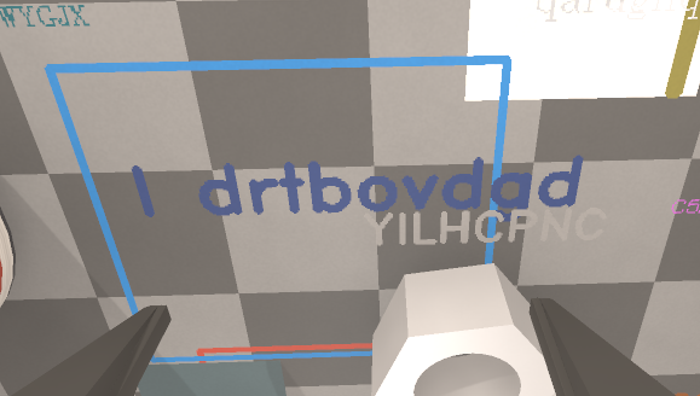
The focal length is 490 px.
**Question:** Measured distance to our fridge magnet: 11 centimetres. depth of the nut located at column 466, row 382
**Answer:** 12.8 centimetres

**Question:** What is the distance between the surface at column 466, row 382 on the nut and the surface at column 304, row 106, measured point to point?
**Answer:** 8.3 centimetres

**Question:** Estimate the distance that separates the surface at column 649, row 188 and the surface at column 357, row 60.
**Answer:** 7.2 centimetres

